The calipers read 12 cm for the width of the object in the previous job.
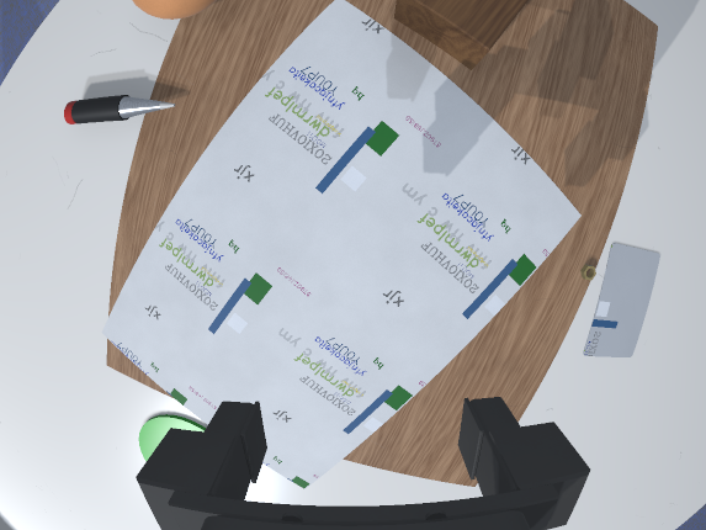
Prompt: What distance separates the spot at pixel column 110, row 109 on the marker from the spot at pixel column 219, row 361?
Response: 19 cm

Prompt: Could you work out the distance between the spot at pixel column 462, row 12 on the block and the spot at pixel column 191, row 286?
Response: 23.2 cm

